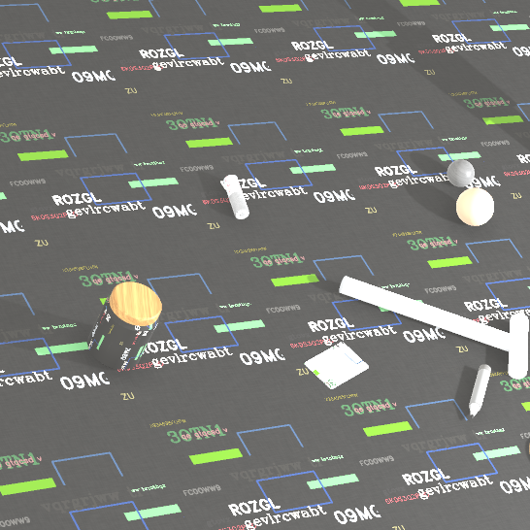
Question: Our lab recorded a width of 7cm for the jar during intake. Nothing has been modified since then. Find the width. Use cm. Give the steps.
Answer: Real size ~ 7.0 cm (as stated)
So the width is 7.0 cm.
